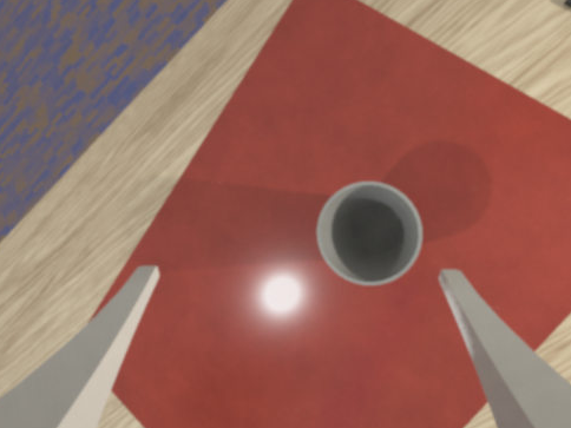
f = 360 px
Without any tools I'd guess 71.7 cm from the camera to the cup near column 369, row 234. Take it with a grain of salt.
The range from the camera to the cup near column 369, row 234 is 39.7 cm.
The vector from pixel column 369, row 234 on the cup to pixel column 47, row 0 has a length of 194.7 cm.
